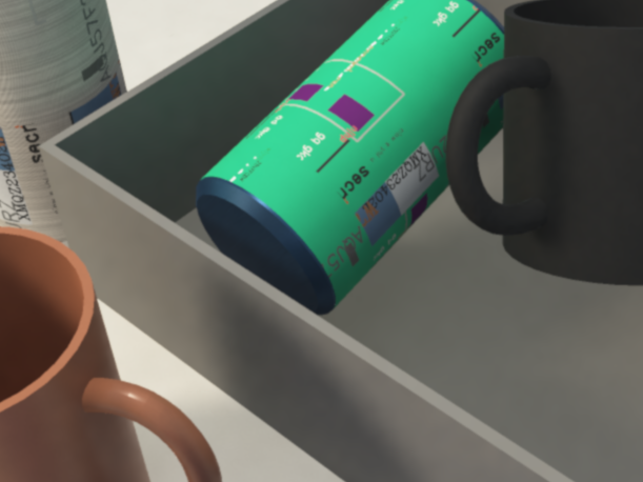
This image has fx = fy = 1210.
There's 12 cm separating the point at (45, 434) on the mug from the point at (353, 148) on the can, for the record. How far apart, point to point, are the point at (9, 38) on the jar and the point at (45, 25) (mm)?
I get 12 millimetres.
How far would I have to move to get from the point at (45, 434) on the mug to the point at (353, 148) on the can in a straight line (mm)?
Straight line: 120 millimetres.
